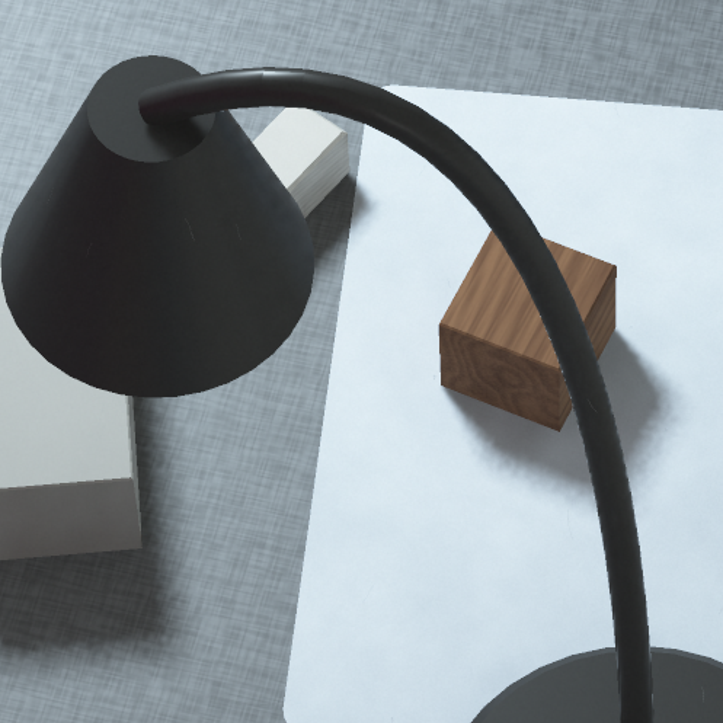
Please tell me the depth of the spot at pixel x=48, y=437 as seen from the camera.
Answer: 6.9 ft
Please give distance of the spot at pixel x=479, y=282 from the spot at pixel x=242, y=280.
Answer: 1.3 ft
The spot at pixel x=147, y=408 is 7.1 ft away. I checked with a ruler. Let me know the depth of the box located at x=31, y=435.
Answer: 6.9 ft
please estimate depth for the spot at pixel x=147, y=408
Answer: 7.1 ft
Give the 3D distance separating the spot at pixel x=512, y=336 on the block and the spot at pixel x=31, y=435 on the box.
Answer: 0.6 ft
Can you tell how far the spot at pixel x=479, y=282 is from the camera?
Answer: 7 ft
